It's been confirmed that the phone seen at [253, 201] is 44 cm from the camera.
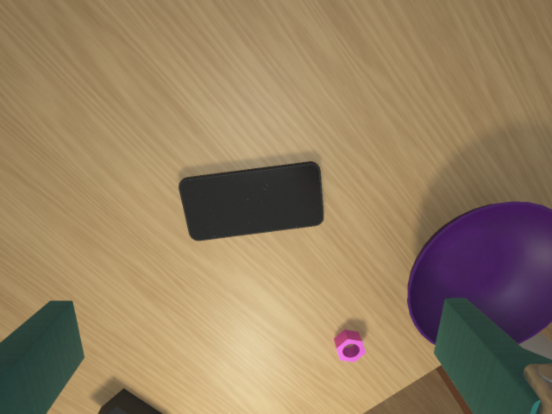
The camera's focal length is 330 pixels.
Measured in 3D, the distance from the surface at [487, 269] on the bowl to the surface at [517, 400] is 48.2 cm.
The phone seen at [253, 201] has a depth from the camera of 44 cm.
